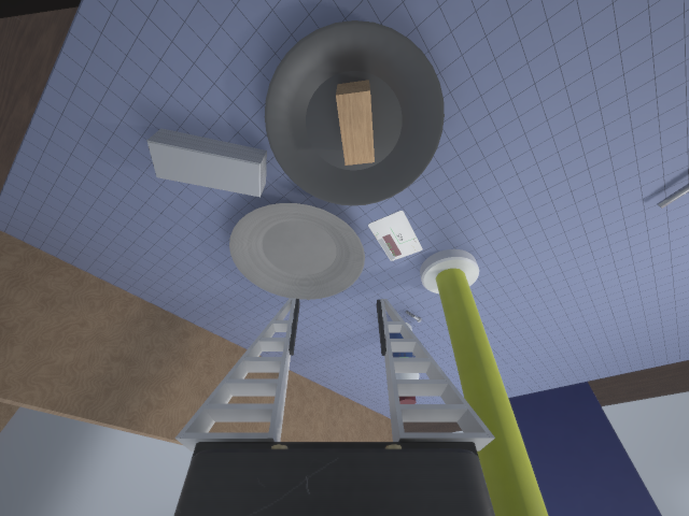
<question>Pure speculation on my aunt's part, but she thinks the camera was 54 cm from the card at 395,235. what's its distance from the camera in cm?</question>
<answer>44 cm</answer>
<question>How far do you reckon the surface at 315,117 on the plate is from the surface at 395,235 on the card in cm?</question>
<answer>20 cm</answer>
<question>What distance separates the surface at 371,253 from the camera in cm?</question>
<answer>47 cm</answer>
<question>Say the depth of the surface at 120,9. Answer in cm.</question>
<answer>26 cm</answer>
